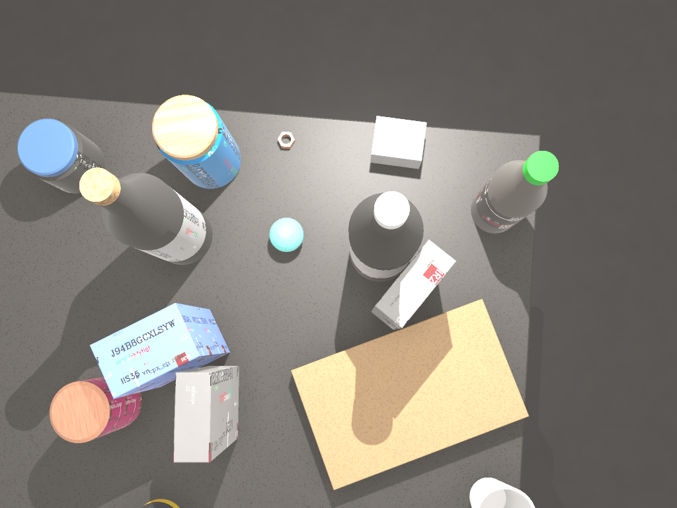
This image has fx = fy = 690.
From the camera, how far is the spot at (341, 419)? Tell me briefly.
32.6 inches.
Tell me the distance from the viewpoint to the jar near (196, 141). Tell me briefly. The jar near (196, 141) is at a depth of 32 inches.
According to the information above, 32 inches.
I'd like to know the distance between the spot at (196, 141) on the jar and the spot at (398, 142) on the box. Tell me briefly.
10.8 inches
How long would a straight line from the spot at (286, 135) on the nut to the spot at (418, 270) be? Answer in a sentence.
It comes to 12.7 inches.
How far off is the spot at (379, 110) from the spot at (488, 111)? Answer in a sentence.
I get 11.8 inches.
